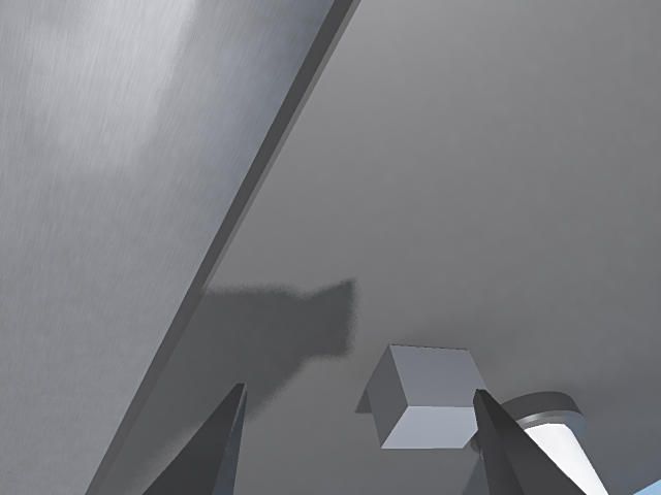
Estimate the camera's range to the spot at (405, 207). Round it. 23 cm.
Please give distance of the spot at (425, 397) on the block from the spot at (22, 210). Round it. 121 cm.
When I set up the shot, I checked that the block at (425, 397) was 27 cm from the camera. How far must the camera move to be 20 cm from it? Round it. 7 cm.
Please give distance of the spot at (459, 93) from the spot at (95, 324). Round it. 147 cm.
